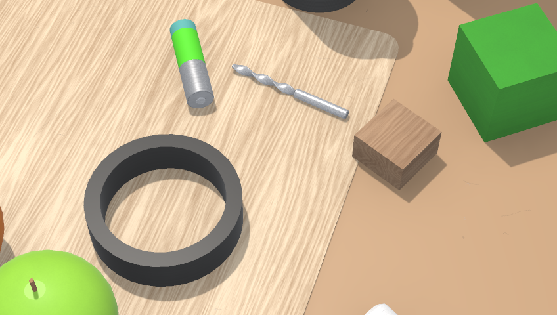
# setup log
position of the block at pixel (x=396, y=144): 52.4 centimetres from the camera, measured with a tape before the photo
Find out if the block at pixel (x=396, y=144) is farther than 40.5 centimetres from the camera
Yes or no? yes
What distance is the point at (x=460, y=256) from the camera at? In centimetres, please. 51 centimetres
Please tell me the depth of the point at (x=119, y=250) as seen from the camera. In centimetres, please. 48.9 centimetres
